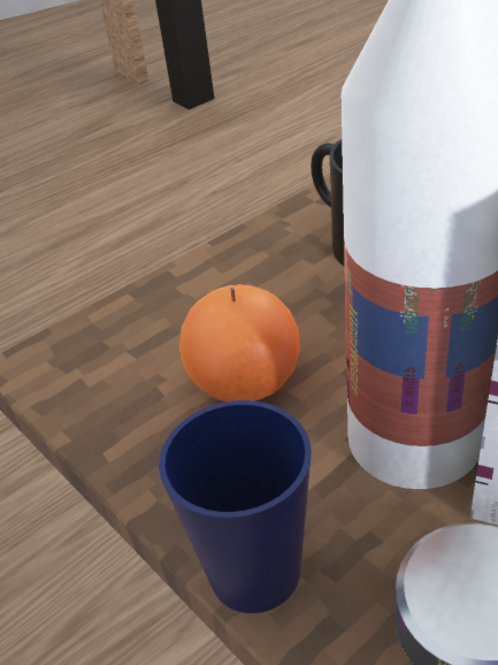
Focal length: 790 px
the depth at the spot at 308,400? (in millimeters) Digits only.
544

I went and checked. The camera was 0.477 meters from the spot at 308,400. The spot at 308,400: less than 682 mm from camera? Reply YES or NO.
YES

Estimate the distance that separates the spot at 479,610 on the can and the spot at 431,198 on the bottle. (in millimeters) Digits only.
175

